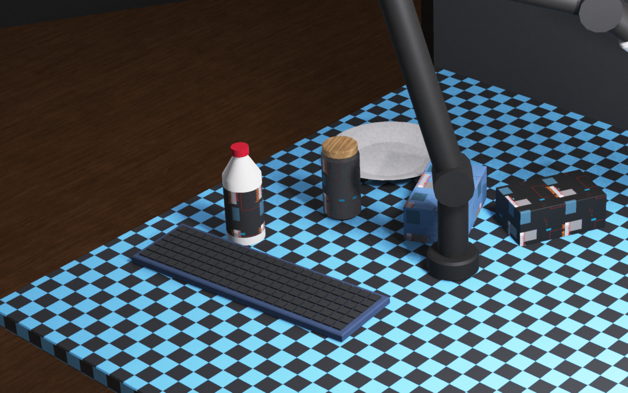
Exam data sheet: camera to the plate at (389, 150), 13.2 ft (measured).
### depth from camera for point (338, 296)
approximately 11.3 ft

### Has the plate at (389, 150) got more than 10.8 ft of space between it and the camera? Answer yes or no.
yes

